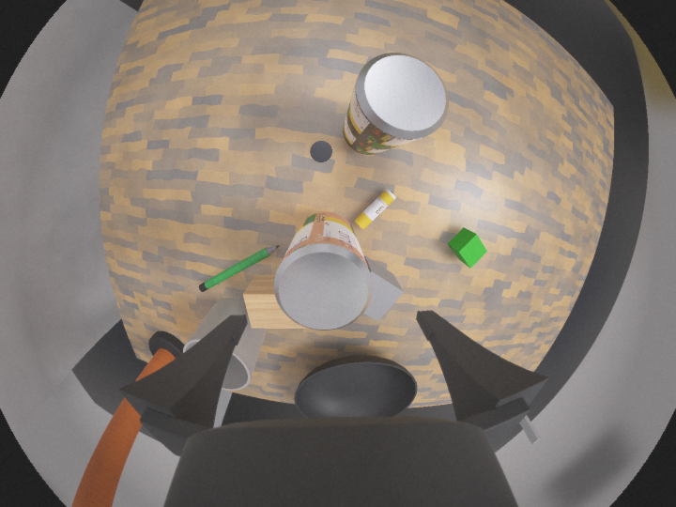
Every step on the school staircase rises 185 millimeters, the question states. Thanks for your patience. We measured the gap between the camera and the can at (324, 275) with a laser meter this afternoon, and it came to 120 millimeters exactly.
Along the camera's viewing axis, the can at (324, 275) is 120 millimeters out.
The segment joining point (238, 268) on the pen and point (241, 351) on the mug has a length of 83 millimeters.
